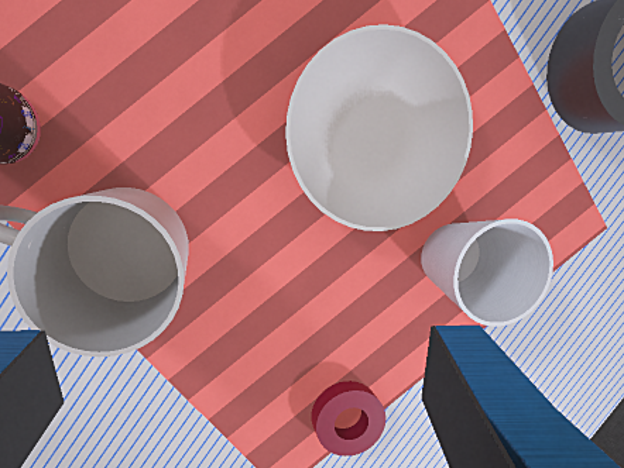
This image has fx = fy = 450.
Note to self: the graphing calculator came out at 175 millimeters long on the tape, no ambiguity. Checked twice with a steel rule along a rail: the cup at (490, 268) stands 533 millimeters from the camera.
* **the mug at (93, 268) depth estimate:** 450 millimeters.
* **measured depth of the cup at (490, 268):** 533 millimeters.
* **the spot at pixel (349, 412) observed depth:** 548 millimeters.
